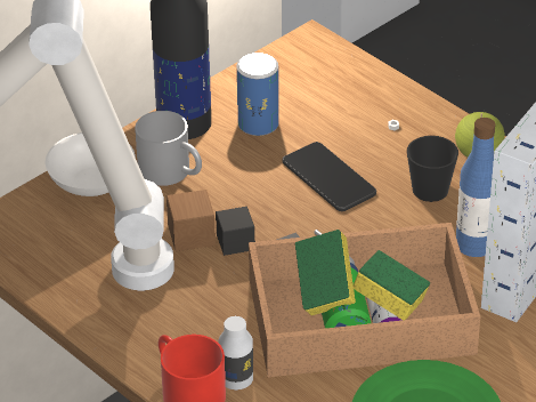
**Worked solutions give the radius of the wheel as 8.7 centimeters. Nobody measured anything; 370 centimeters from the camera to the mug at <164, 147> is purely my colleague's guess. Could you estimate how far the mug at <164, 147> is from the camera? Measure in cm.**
301 centimeters

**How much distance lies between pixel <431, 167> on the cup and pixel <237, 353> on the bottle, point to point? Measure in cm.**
48 centimeters

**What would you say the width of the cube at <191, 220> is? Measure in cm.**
7 centimeters

